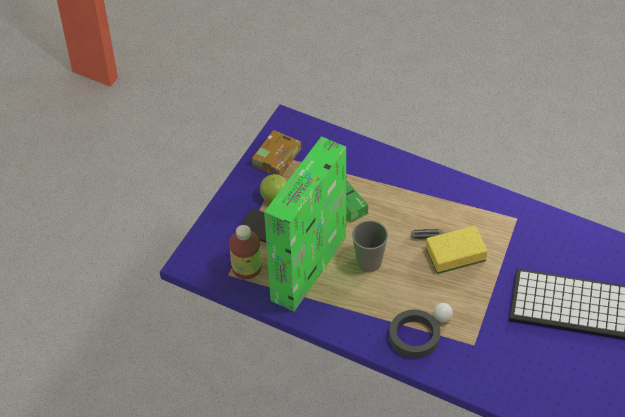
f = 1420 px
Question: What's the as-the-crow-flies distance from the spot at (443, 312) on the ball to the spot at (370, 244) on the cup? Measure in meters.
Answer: Somewhere around 0.23 m.

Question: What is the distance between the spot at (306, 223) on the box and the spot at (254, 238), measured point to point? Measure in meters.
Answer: 0.18 m

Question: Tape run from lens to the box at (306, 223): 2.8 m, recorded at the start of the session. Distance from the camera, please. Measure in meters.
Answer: Using the given value, 2.8 m.

